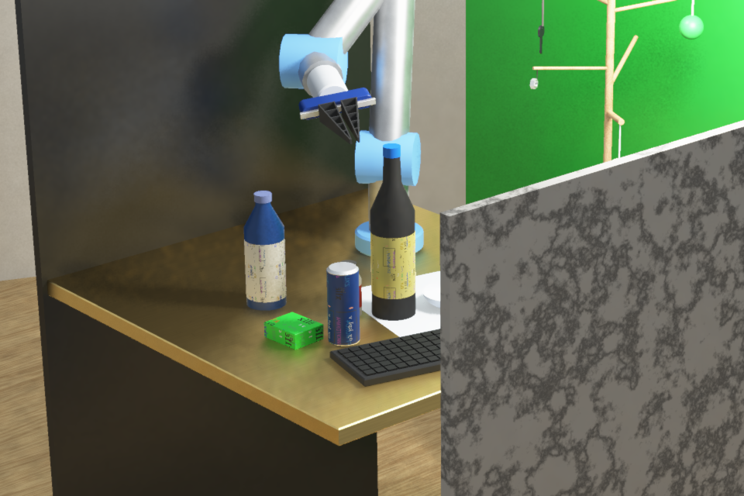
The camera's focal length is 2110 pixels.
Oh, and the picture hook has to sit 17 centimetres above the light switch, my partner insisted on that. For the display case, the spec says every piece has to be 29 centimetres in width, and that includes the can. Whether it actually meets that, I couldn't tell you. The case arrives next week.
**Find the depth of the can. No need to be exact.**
347 centimetres

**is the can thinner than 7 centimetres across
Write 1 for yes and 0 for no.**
1

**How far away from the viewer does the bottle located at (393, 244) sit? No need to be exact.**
356 centimetres

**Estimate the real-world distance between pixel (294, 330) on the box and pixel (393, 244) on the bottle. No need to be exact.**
22 centimetres

